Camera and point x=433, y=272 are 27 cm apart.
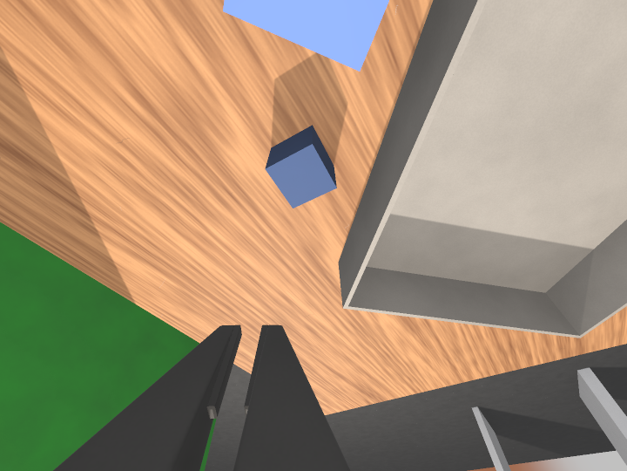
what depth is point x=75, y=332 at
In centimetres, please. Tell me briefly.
That's 49 centimeters.
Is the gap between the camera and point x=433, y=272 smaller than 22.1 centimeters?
no
